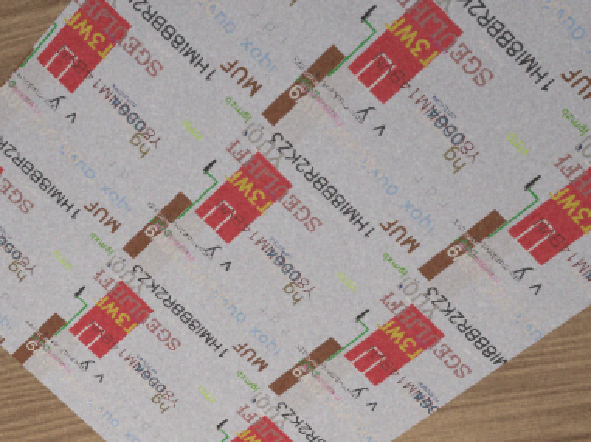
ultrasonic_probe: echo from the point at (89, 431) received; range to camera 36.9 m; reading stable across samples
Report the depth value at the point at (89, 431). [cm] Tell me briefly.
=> 36.9 m can't be right. It looks like about 36.9 centimetres.
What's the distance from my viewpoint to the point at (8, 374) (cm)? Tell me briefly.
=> It's 36.4 centimetres away.
